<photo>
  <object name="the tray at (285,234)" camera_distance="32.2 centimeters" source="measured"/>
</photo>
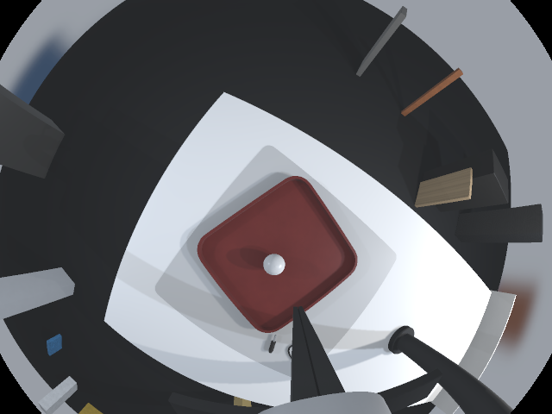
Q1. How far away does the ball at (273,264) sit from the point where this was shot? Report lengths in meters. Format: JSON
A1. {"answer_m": 0.281}

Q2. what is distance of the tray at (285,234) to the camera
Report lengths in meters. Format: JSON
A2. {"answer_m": 0.322}

